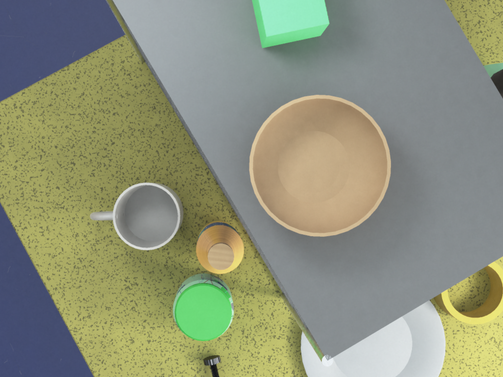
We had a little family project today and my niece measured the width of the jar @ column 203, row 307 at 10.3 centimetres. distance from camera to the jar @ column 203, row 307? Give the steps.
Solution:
True span = 10.3 cm (as stated)
Edge pixels: (173, 307), (233, 307)
Apparent span = 233 - 173 = 60 px
Focal length ≈ 780 px
Distance = focal length * true span / apparent span = 780 * 10.3 / 60 = 133.9 cm
